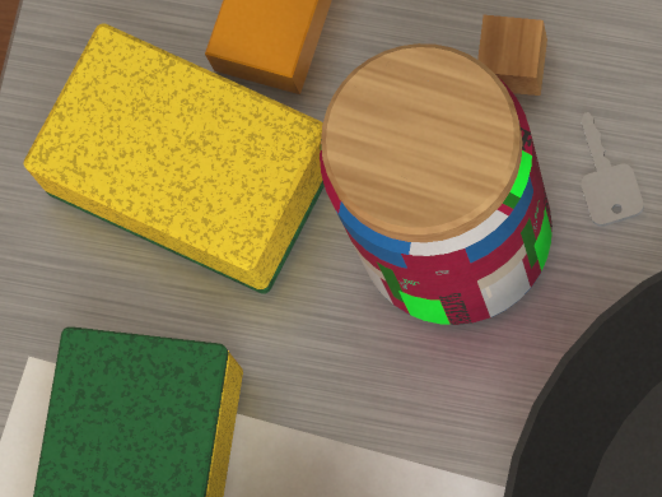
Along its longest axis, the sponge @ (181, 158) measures 10.5cm.
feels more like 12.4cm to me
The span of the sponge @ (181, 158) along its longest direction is 10.5cm.
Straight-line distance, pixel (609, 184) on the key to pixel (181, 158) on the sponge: 16.6cm.
